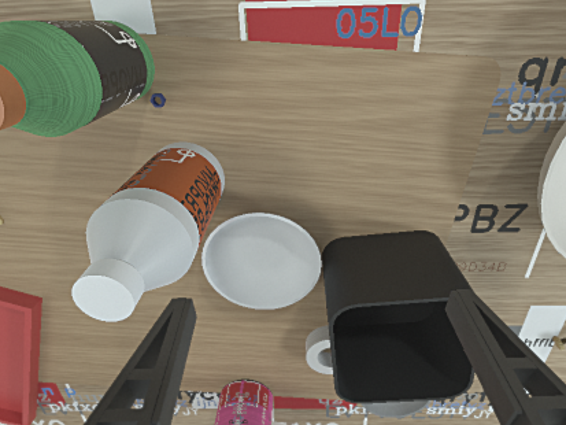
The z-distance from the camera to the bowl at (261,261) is 0.338 meters.
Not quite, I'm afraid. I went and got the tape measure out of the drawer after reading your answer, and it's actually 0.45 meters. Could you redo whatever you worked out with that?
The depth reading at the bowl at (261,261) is 0.45 meters.
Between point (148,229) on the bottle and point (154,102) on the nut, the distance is 0.166 meters.
